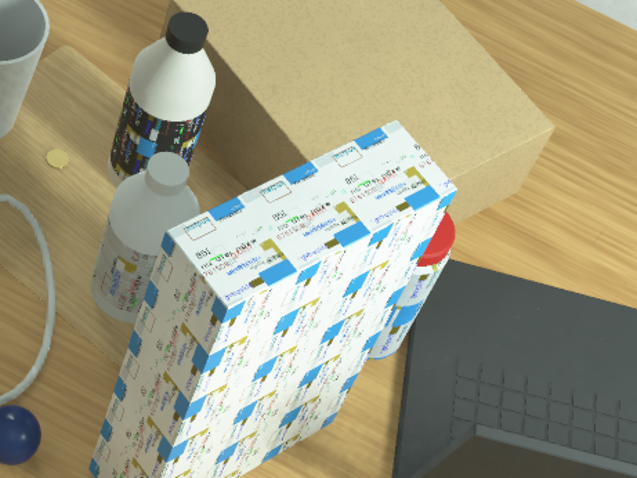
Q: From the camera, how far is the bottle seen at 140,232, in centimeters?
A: ~124.7 cm
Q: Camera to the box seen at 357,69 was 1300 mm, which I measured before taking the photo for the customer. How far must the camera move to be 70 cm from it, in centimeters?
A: 60 cm
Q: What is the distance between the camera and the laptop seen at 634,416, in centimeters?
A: ~127.4 cm
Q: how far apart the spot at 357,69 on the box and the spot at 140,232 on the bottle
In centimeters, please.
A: ~24.6 cm
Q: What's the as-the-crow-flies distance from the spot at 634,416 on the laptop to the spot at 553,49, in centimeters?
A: ~35.9 cm
